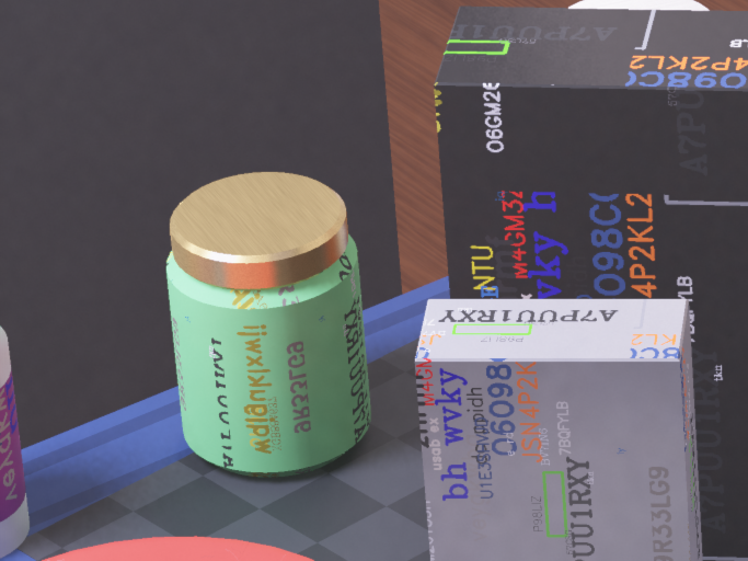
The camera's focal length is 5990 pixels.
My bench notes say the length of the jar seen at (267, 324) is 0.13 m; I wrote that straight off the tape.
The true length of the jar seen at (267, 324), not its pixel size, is 0.13 m.
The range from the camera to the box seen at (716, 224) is 2.4 m.
